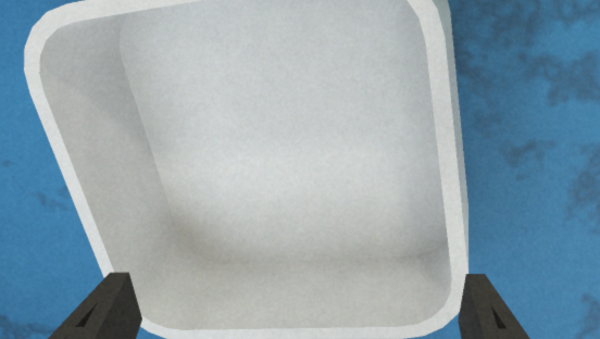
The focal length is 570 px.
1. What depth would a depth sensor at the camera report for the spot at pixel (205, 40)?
0.329 metres.
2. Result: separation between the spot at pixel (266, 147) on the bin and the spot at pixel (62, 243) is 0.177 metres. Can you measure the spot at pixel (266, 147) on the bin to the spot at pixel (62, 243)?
0.177 metres.
